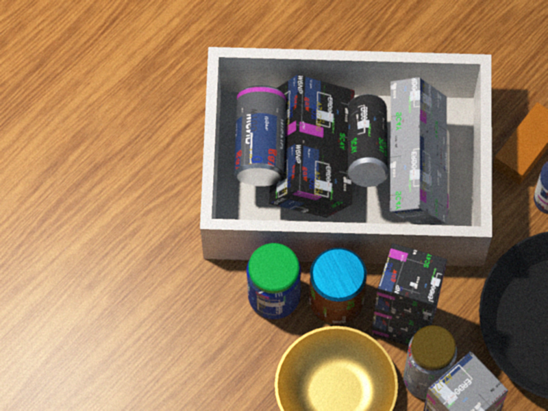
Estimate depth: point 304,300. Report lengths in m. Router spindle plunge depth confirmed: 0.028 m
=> ~2.9 m
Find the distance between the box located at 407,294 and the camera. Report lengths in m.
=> ~2.7 m
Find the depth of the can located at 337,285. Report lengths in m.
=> ~2.8 m
